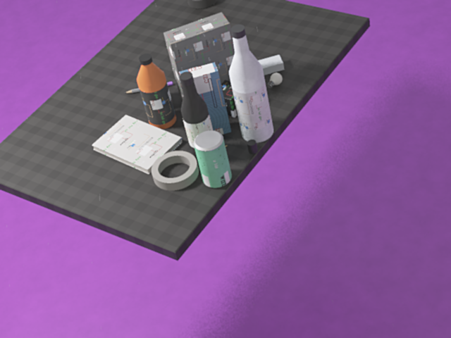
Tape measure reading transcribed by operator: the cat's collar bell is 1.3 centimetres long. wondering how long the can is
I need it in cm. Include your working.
Distance from the camera ~ 207.7 cm
Edges: (205, 131), (220, 187)
Apparent span = sqrt((220 - 205)**2 + (187 - 131)**2) = 58 px
Focal length ~ 930 px
Real span = distance from the camera * apparent span / focal length = 207.7 * 58 / 930 = 13.0 cm
